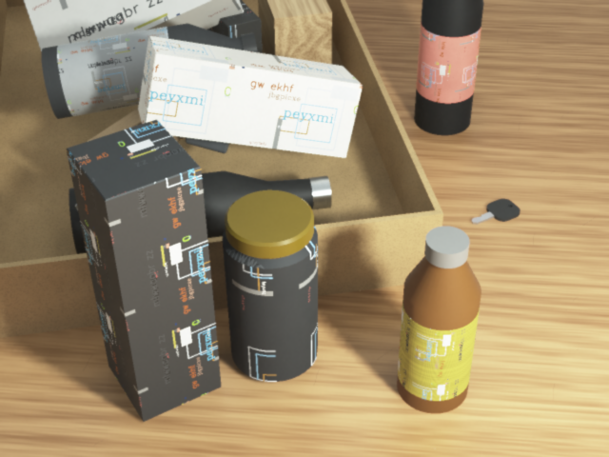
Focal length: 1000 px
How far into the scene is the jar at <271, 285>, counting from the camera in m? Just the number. 0.718
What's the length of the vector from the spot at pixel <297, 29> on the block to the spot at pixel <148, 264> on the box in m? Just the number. 0.484
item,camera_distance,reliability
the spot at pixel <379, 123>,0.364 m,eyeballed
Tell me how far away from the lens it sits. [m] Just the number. 1.007
